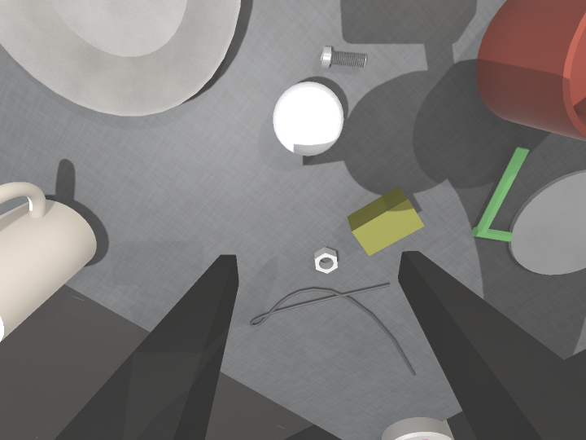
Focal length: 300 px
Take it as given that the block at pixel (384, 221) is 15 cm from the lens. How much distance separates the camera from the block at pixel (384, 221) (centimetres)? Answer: The distance from the camera to the block at pixel (384, 221) is 15 cm.
